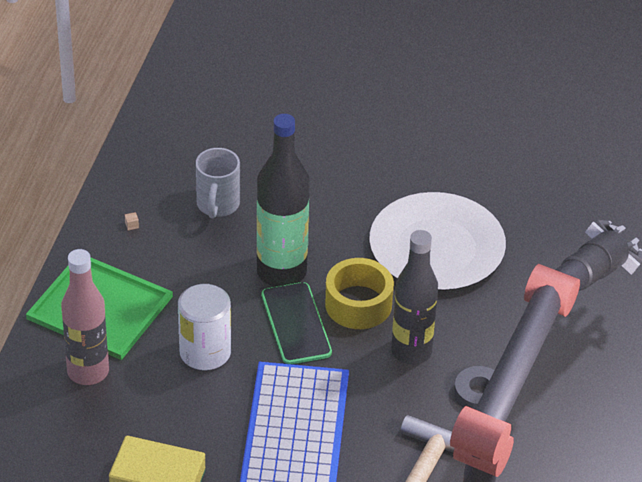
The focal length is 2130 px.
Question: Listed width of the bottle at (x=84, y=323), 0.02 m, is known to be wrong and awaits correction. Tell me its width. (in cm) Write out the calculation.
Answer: Depth ≈ 295.7 cm
Edges: (62, 318), (105, 315)
Apparent size = √((105 - 62)² + (318 - 315)²) = 43 px
Actual size = depth × apparent size / focal length = 295.7 × 43 / 2130 = 6.0 cm
